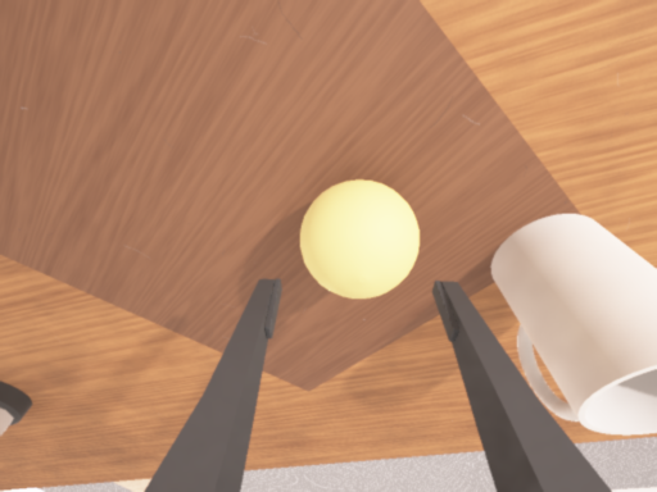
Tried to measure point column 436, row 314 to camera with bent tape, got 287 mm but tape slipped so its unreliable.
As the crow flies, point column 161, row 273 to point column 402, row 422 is 340 mm.
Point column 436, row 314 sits 261 mm from the camera.
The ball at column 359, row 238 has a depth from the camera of 140 mm.
